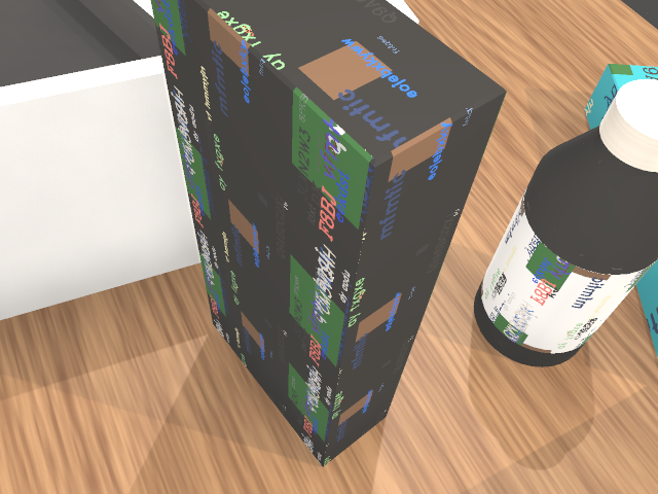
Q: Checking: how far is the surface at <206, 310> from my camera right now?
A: 304 millimetres
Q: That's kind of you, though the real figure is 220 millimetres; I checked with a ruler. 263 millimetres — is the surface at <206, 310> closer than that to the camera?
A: Yes
